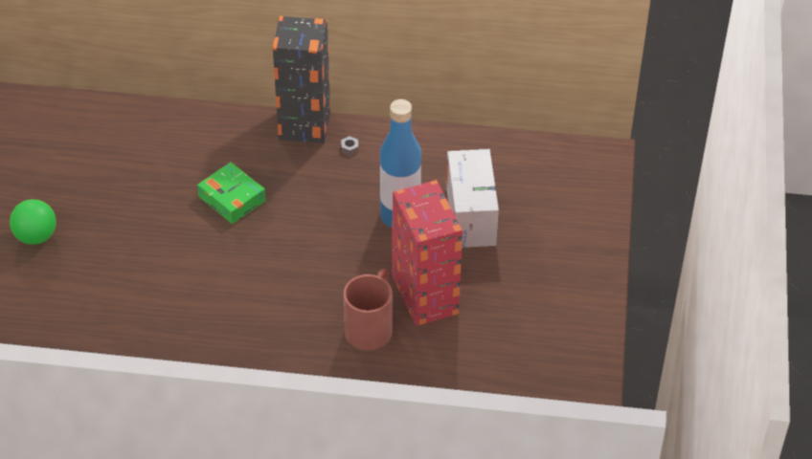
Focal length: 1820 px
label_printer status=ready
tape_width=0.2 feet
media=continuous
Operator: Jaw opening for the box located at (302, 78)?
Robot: 0.3 feet
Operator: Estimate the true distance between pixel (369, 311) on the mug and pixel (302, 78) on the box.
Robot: 1.4 feet
